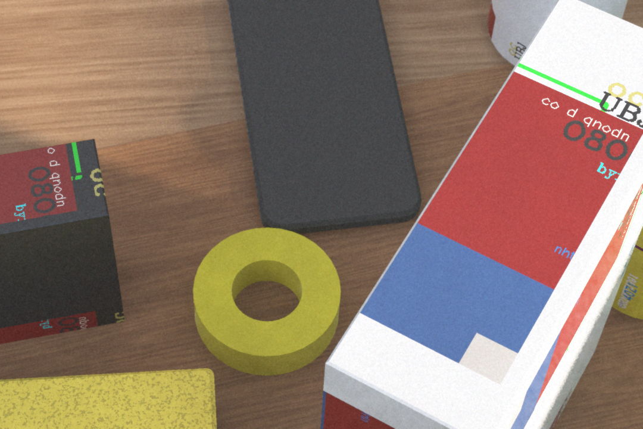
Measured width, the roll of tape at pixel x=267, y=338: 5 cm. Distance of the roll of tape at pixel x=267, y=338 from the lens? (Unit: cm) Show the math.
Physical size ≈ 5.0 cm (given)
Edges: (194, 301), (339, 301)
Size in pixels = 339 - 194 = 145 px
Focal length ≈ 1590 px
Depth = focal length × physical size / size in pixels = 1590 × 5.0 / 145 = 54.8 cm
